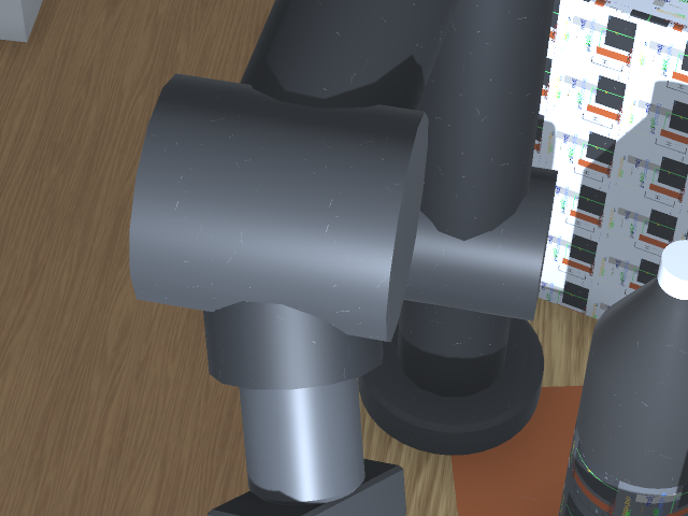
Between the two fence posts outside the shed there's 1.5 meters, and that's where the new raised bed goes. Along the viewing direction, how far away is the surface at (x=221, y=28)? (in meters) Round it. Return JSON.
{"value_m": 2.6}

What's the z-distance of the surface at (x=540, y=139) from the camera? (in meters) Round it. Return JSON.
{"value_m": 1.3}

